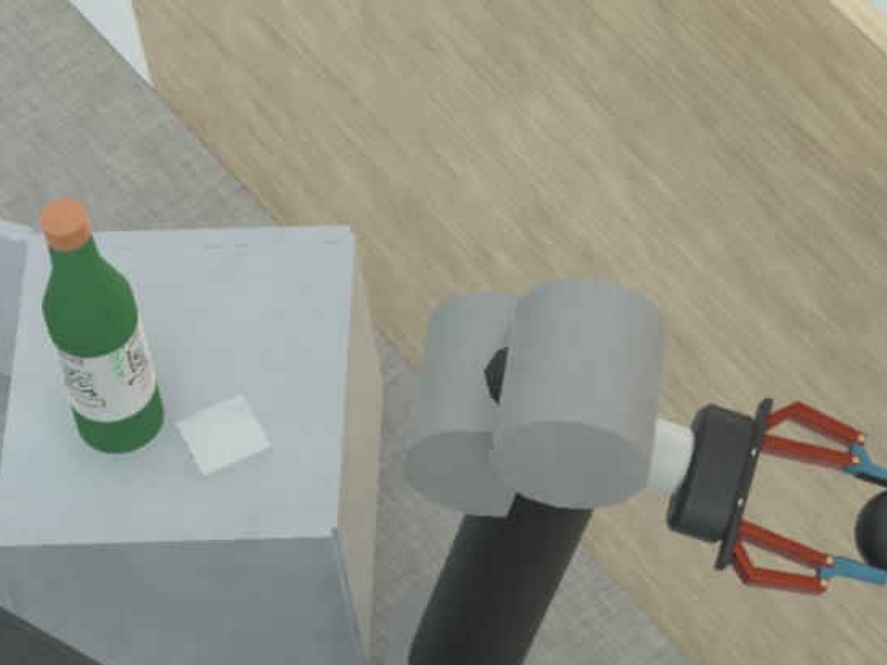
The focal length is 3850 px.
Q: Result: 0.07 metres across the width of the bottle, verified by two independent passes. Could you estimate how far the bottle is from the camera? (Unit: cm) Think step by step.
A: Actual size = 7.0 cm (as stated)
Edge pixels: (50, 338), (136, 313)
Size in pixels = sqrt((136 - 50)**2 + (338 - 313)**2) = 90 px
Depth = focal length * actual size / size in pixels = 3850 * 7.0 / 90 = 299.4 cm
